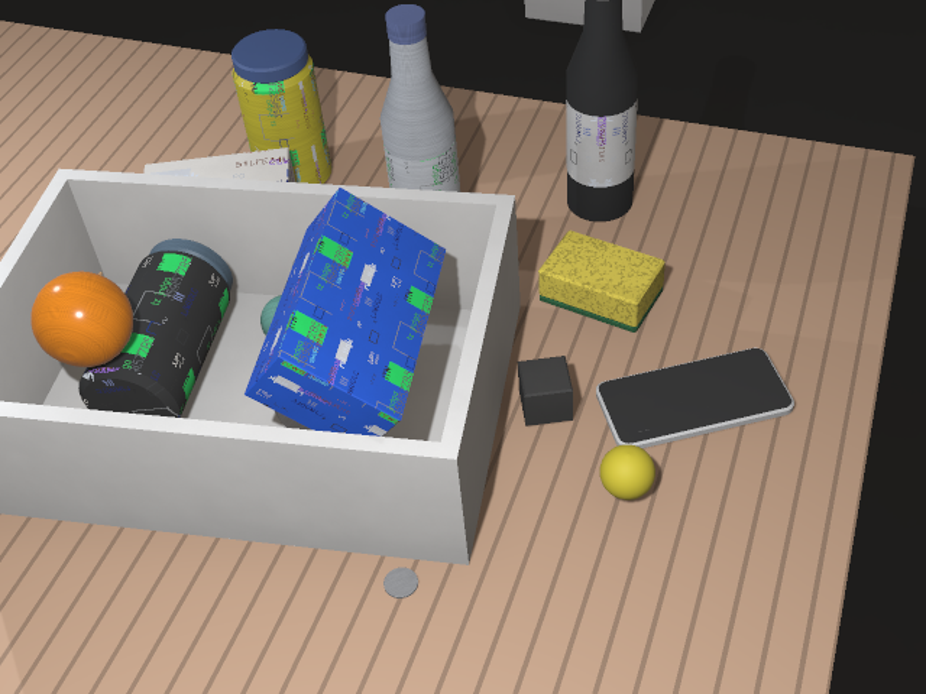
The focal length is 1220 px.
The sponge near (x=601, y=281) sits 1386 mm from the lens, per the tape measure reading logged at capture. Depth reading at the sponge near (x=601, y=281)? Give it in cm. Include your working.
Distance from the camera = 138.6 cm (from the question)
There's nothing to calculate: the depth is 138.6 cm.
